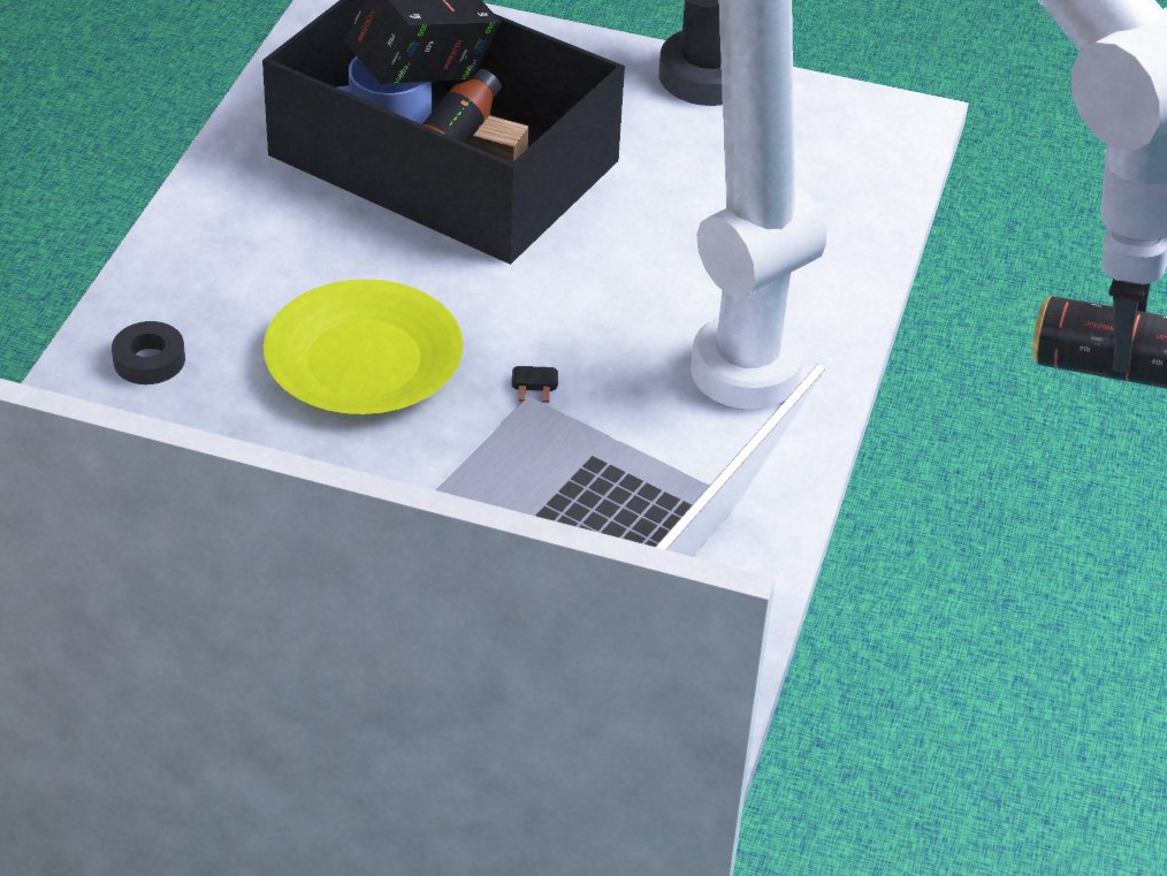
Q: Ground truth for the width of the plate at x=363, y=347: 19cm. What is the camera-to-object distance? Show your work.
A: Physical span ≈ 19.0 cm (your figure)
Edge pixels: (264, 346), (462, 346)
Span in pixels = 462 - 264 = 198 px
Focal length ≈ 2390 px
Depth = focal length * physical span / span in pixels = 2390 * 19.0 / 198 = 229.3 cm
